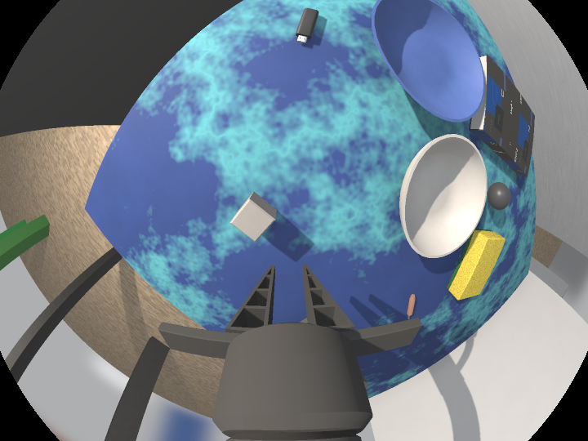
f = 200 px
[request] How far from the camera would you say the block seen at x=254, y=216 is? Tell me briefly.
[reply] Estimated at 0.164 metres.
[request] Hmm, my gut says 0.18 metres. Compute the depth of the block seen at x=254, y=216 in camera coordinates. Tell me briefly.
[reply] Estimated at 0.164 metres.
